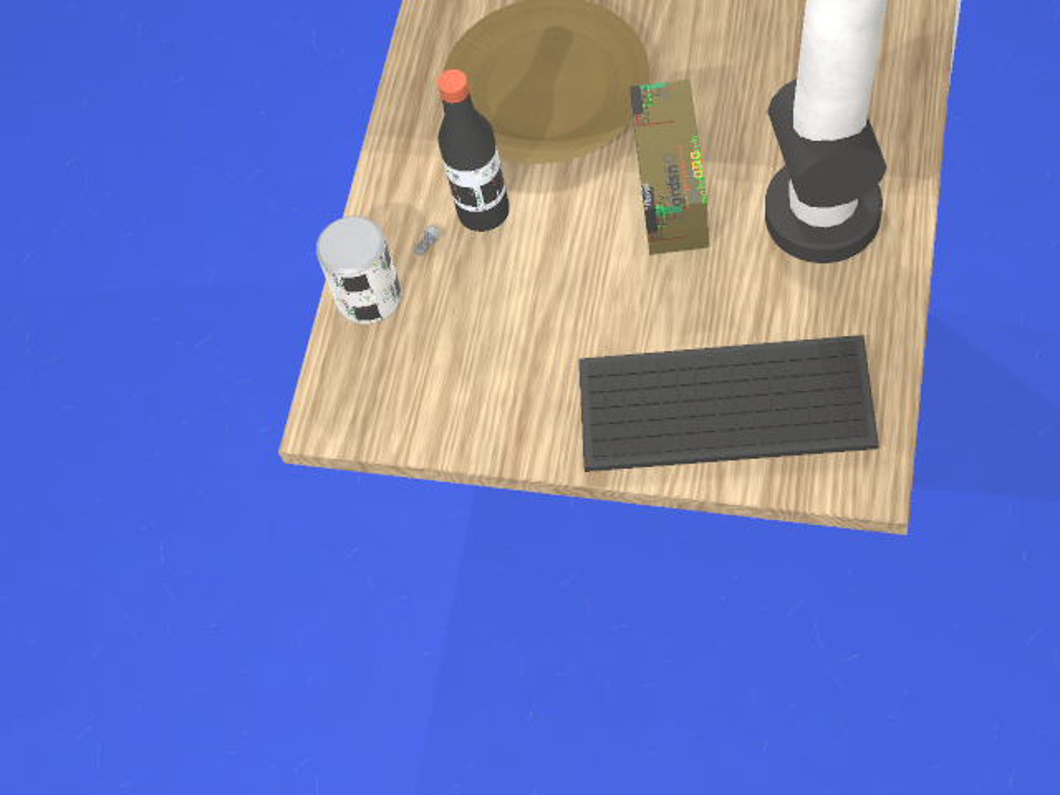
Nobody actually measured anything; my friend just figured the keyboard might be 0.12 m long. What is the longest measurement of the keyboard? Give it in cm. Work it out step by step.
Distance from the camera ≈ 186.6 cm
Edges: (581, 414), (870, 391)
Apparent size = √((870 − 581)² + (414 − 391)²) = 290 px
Focal length ≈ 1800 px
True size = distance from the camera × apparent size ÷ focal length = 186.6 × 290 ÷ 1800 = 30.1 cm
